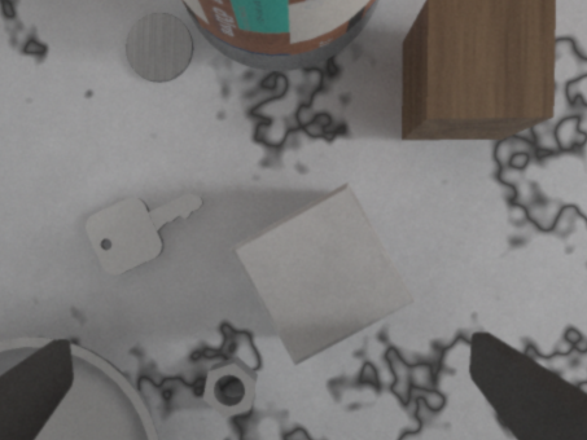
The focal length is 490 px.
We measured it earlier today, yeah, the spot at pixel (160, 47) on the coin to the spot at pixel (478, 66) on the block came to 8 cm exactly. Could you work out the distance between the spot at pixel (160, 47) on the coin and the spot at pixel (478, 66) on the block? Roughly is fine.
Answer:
8 cm
